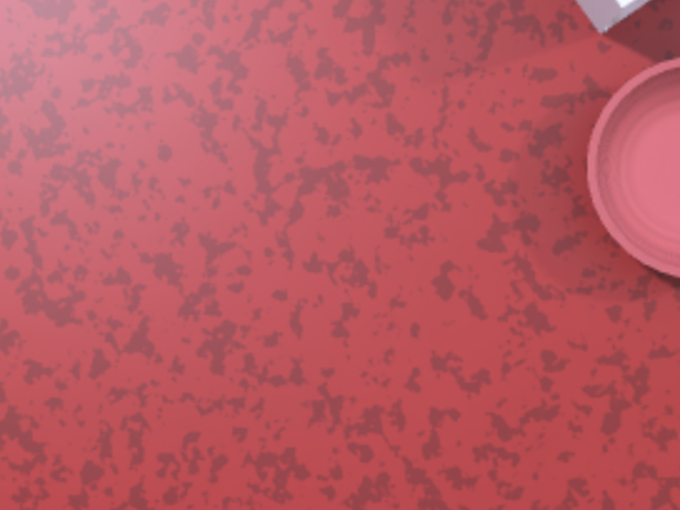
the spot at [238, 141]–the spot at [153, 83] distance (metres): 0.04
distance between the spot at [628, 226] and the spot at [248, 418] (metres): 0.15
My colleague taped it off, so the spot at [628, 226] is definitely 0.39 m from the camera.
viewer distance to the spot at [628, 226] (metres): 0.39
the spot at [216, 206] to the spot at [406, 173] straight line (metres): 0.07
